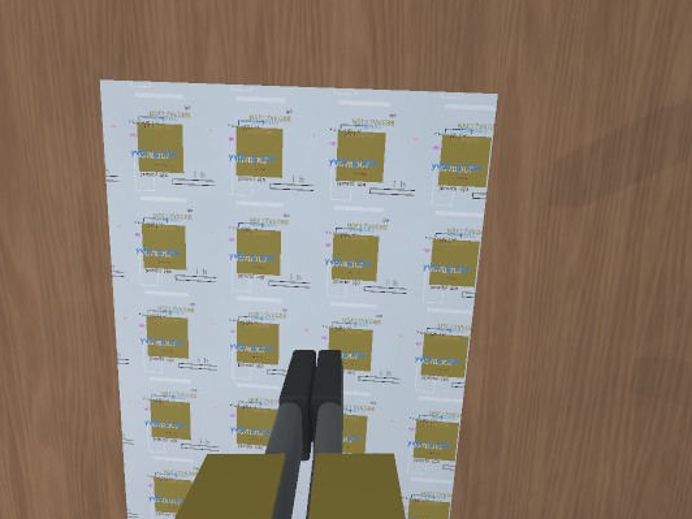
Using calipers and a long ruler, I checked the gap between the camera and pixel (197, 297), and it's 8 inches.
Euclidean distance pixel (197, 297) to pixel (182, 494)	5 inches
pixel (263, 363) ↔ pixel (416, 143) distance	6 inches
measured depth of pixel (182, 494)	9 inches
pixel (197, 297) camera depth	8 inches
